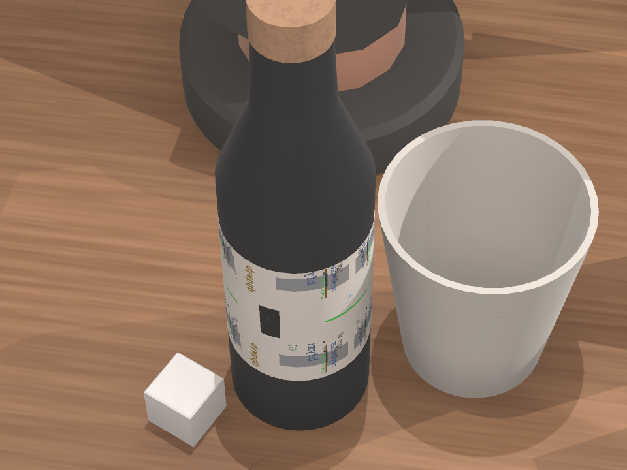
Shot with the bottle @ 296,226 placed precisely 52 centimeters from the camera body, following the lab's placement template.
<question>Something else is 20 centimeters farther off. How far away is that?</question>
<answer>It works out to 72 centimeters.</answer>
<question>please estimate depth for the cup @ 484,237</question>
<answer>That's 63.1 centimeters.</answer>
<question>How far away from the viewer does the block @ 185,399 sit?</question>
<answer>Depth: 59.9 centimeters.</answer>
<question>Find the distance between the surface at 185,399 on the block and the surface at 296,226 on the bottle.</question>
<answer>I get 10.6 centimeters.</answer>
